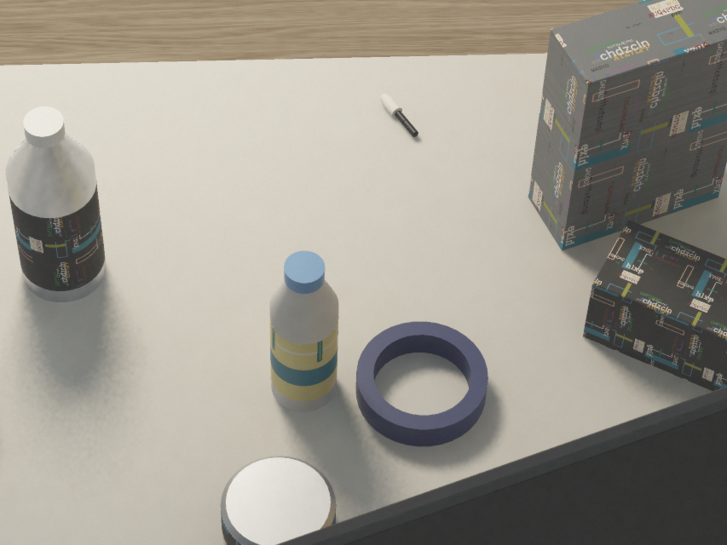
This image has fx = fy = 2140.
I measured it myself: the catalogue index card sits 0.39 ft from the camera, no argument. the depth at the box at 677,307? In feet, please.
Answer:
5 ft
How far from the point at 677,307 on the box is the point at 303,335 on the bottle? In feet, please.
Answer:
1 ft
